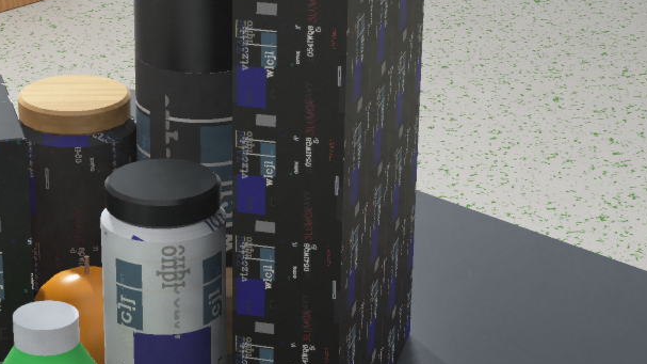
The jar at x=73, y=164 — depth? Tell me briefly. About 109.2 cm.
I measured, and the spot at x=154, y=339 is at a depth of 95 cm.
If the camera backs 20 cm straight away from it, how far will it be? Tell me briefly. That would be 115 cm.
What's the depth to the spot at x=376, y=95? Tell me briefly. The camera is 93.3 cm from the spot at x=376, y=95.
